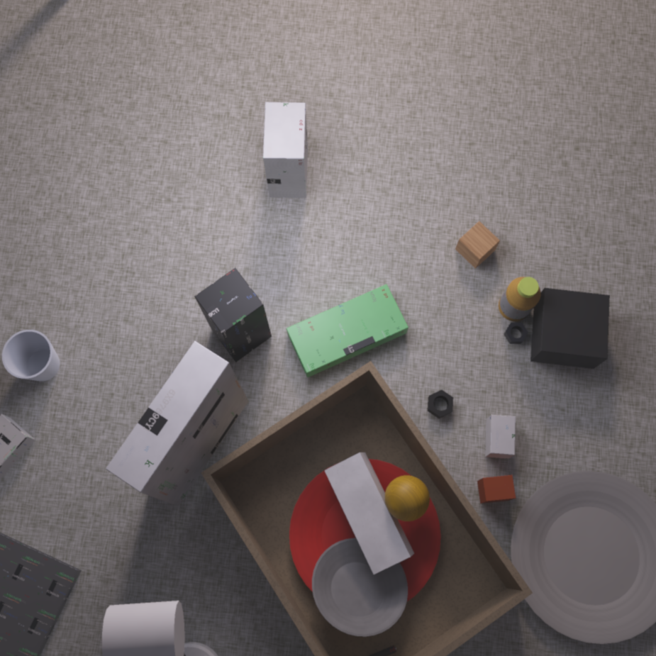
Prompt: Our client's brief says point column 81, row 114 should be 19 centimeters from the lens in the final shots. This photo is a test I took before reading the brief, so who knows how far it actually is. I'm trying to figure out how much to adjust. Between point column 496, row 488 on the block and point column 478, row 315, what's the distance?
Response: Close to 29 centimeters.

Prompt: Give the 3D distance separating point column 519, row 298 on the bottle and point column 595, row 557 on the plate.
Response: roughly 41 centimeters

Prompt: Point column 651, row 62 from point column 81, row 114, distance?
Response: Around 103 centimeters.

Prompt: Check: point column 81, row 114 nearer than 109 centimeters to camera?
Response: No.

